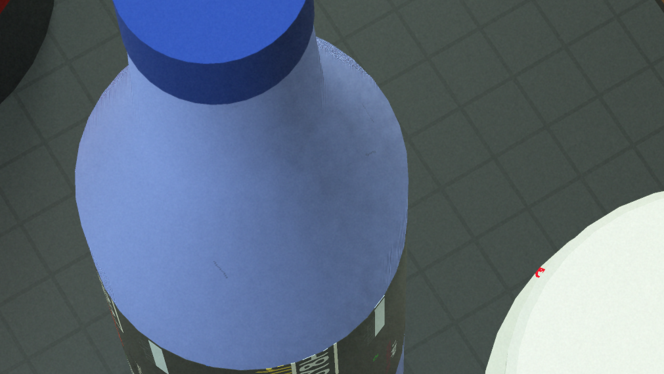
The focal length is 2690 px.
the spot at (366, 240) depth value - 0.47 m
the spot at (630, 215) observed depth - 0.5 m
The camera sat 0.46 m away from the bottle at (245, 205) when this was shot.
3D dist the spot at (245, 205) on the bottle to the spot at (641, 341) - 0.09 m
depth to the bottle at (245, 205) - 0.46 m
